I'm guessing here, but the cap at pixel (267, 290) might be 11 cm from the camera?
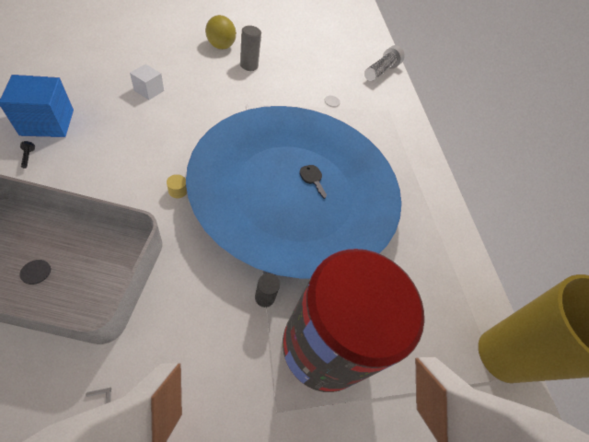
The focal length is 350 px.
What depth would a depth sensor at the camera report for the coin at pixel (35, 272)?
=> 28.9 cm
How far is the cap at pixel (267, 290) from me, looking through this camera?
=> 28.4 cm
